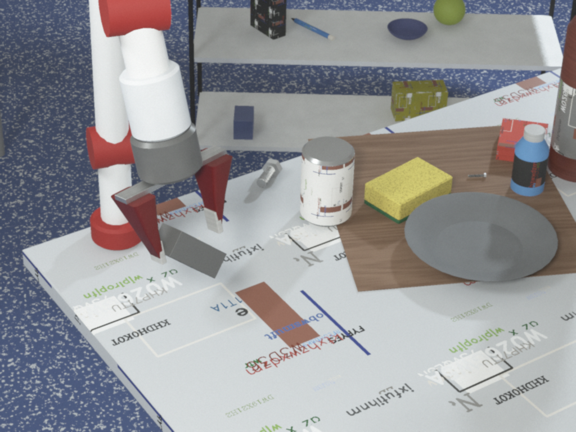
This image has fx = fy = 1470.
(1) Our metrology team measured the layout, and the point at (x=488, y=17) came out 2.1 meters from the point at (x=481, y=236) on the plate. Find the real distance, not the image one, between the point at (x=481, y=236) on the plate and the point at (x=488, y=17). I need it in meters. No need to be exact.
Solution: I get 2.1 meters.
